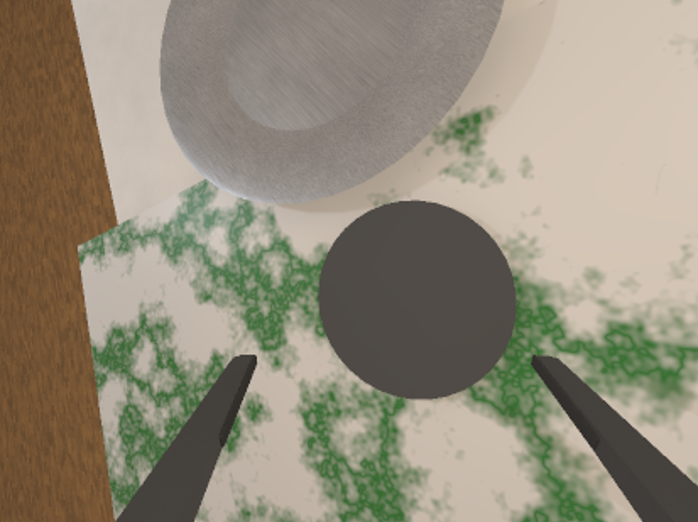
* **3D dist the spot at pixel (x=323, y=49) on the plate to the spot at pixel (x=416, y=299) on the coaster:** 14.3 cm
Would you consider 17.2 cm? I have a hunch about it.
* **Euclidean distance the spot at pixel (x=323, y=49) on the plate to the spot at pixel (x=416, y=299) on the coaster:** 14.3 cm
